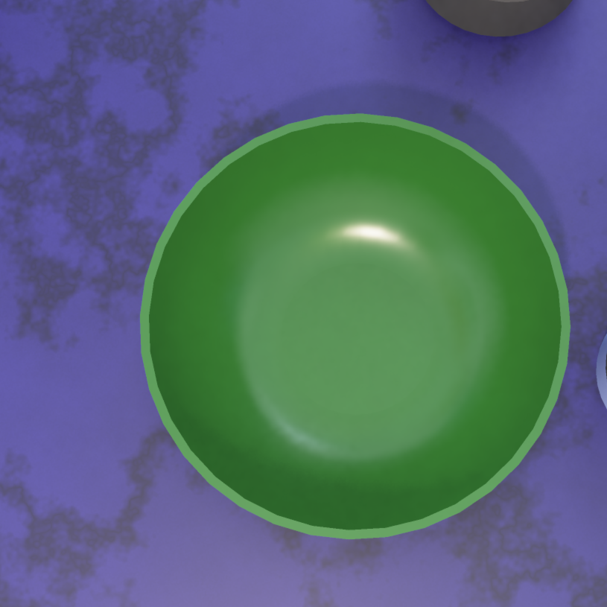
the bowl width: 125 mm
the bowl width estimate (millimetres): 125
